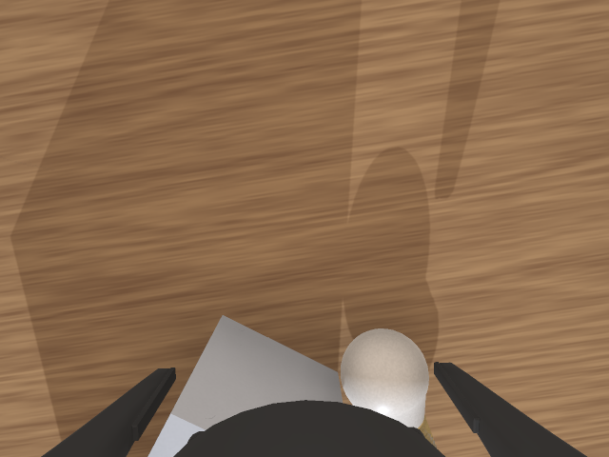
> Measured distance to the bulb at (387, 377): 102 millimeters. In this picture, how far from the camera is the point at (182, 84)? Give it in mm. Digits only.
112
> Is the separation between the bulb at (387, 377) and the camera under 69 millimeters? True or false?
false
